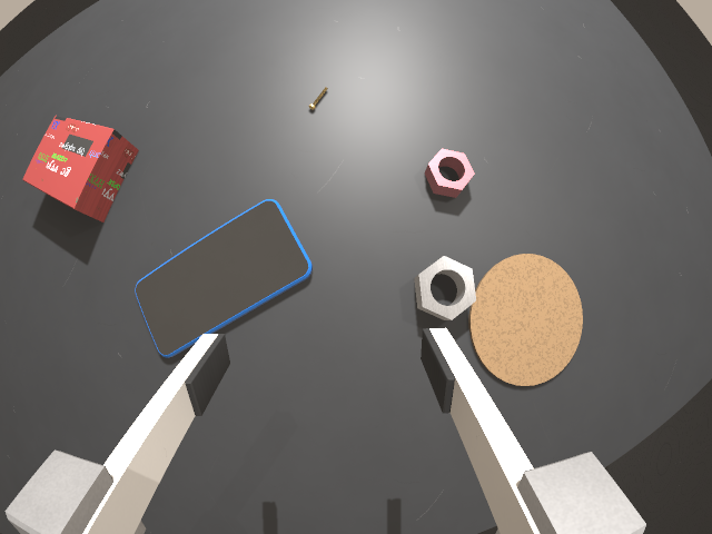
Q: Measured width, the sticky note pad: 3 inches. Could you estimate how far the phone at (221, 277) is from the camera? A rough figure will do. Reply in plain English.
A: That's 9 inches.
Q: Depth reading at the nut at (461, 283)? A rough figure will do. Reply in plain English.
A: Roughly 9 inches.
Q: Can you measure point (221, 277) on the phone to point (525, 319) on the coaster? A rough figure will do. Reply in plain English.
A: It's about 9 inches.
